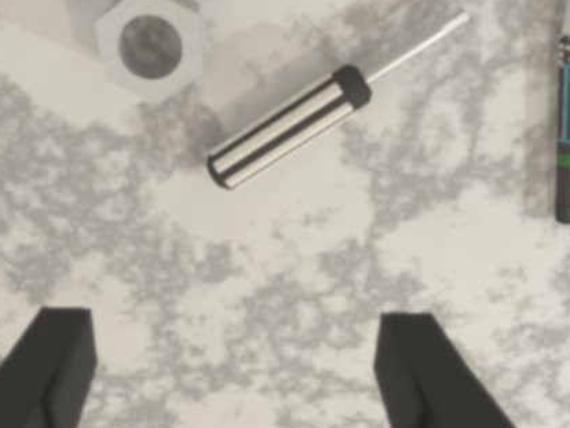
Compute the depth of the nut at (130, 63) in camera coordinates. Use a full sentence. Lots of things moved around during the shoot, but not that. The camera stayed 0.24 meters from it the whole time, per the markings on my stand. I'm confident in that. The camera sees the nut at (130, 63) at a depth of 0.24 meters.
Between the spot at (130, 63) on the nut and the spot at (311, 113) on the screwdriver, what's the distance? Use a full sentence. Going straight from the spot at (130, 63) on the nut to the spot at (311, 113) on the screwdriver covers 0.081 meters.
